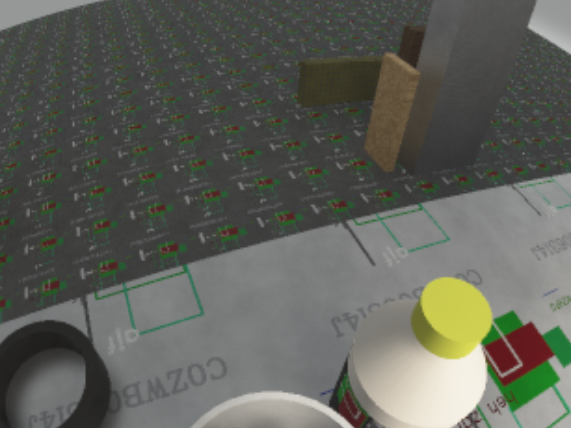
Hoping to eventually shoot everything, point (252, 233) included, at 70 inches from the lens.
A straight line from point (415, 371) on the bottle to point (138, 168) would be 60 inches long.
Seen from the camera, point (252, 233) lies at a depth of 51 inches.
